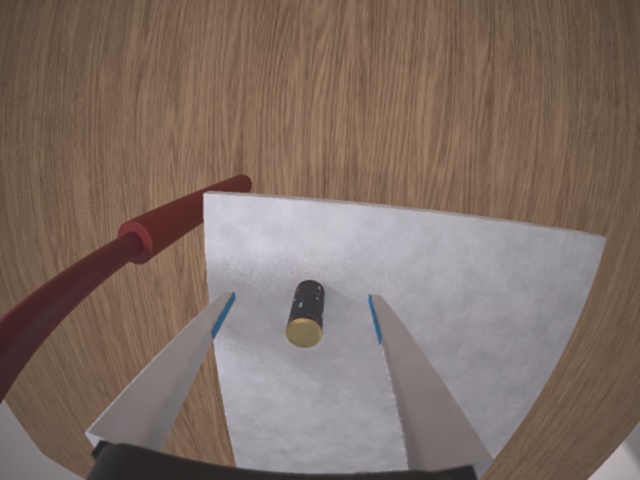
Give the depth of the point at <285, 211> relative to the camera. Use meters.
Looks like 0.502 m.
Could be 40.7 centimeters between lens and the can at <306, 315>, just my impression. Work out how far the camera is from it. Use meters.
Roughly 0.423 m.
